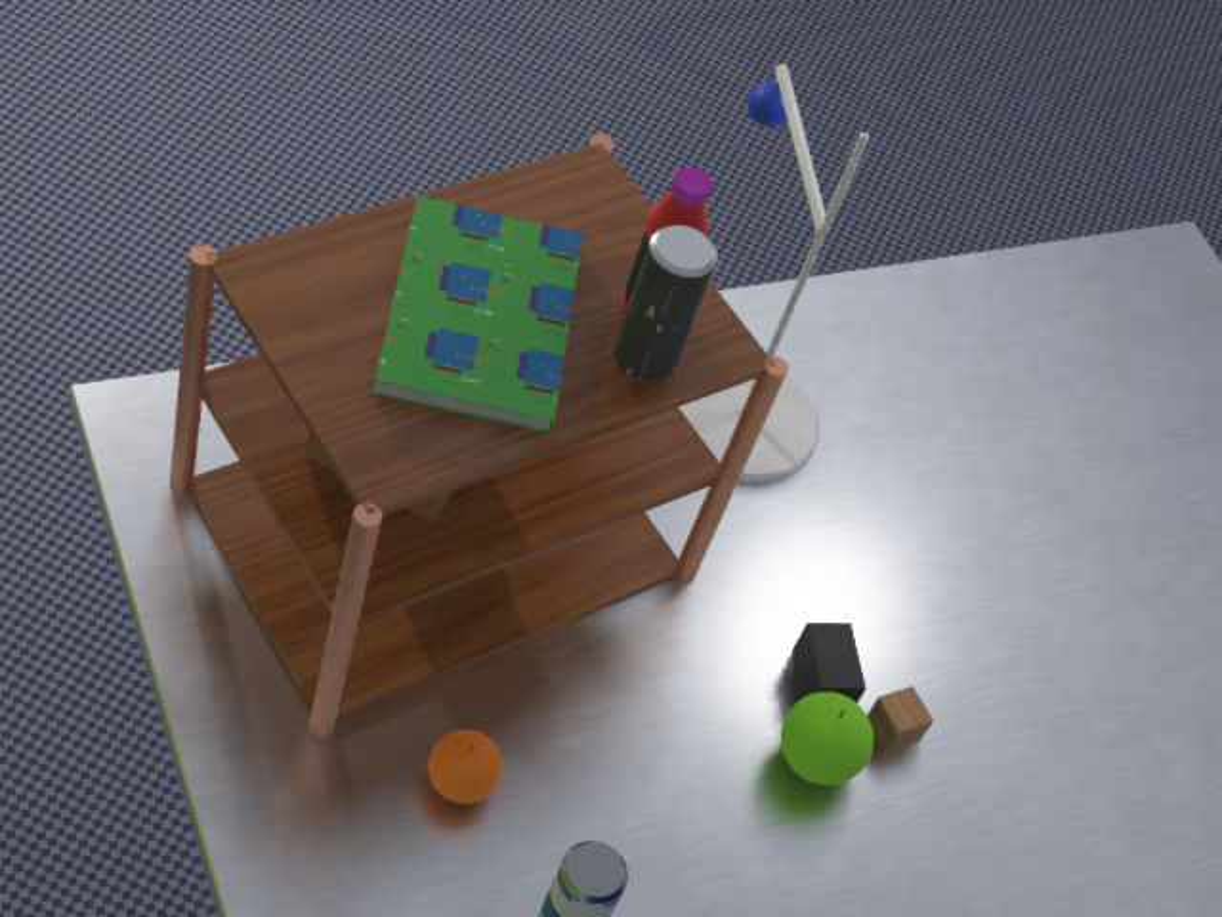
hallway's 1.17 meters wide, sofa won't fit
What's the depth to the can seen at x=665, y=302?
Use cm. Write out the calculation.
Real size ≈ 5.2 cm
Opposite edges: (632, 292), (695, 314)
Size in the image = √((695 - 632)² + (314 - 292)²) = 67 px
Focal length ≈ 2030 px
Depth = focal length × real size / size in the image = 2030 × 5.2 / 67 = 157.6 cm
